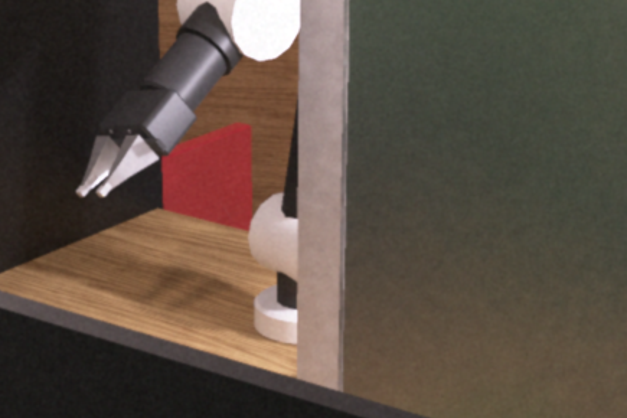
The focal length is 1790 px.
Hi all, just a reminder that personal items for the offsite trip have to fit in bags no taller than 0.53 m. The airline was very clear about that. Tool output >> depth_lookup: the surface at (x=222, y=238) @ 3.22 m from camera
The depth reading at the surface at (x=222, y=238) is 3.22 m.
